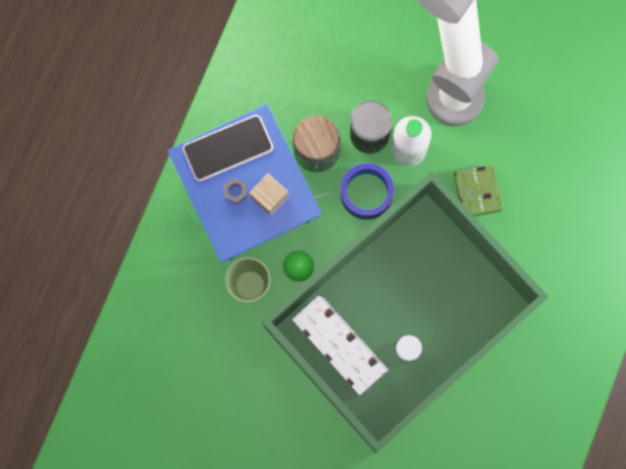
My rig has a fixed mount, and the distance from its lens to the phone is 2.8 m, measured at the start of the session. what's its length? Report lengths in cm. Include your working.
Distance = 280.0 cm (your figure)
Endpoints: (189, 164), (266, 131)
Size in pixels = √((266 - 189)² + (164 - 131)²) = 84 px
Focal length ≈ 1350 px
True size = distance × size in pixels / focal length = 280.0 × 84 / 1350 = 17.4 cm
